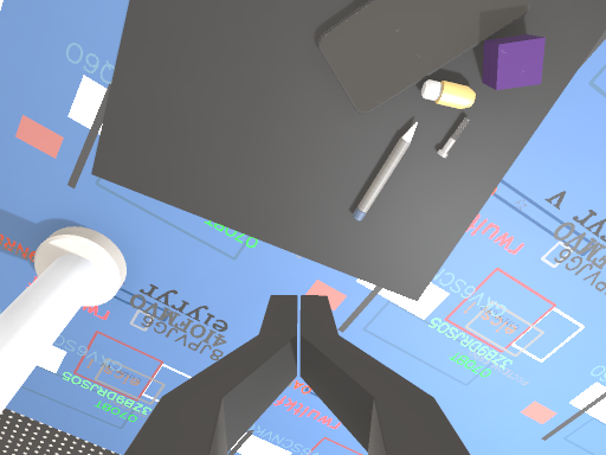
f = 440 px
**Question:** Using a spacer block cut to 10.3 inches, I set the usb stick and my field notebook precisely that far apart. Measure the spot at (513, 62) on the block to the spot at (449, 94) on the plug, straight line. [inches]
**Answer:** Taking depth into account, the spot at (513, 62) on the block and the spot at (449, 94) on the plug are 2 inches apart.

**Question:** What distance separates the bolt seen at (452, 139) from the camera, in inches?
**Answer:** The camera is separated from the bolt seen at (452, 139) by 15.6 inches.

